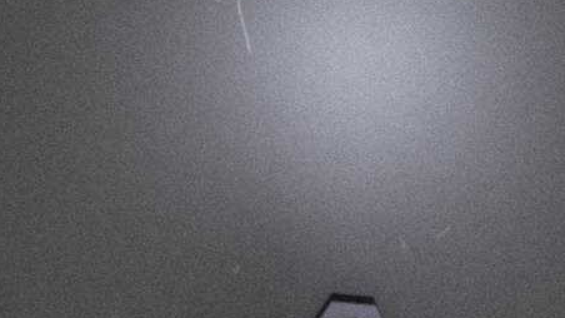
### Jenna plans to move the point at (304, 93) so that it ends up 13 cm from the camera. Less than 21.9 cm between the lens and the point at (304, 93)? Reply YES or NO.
YES

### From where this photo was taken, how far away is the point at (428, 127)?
17.3 cm

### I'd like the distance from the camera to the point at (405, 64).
17.3 cm

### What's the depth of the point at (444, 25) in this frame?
17.2 cm

